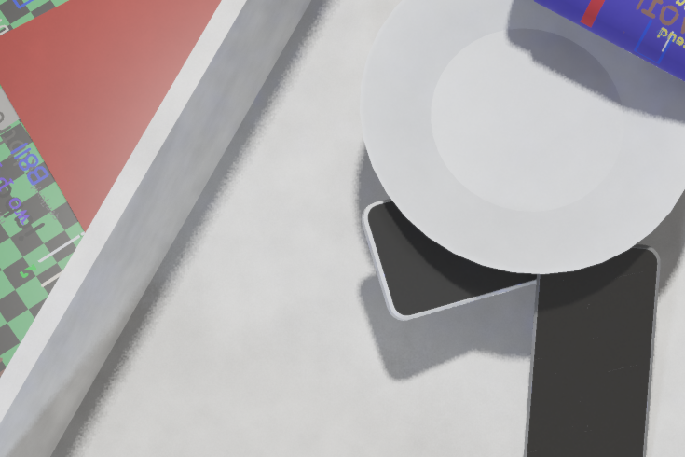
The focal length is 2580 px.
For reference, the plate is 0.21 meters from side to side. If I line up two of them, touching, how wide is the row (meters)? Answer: It works out to 0.42 meters.
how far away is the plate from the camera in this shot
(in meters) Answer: 1.61 meters from the camera.
